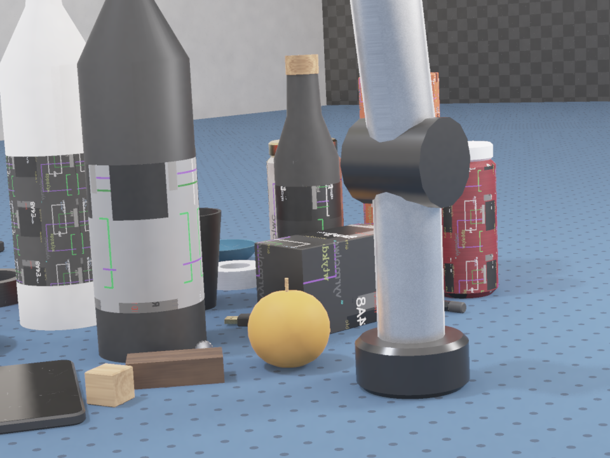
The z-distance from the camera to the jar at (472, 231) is 106 centimetres.
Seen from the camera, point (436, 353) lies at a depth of 76 centimetres.
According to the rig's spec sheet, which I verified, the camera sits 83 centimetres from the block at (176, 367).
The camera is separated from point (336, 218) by 105 centimetres.
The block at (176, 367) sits 83 centimetres from the camera.
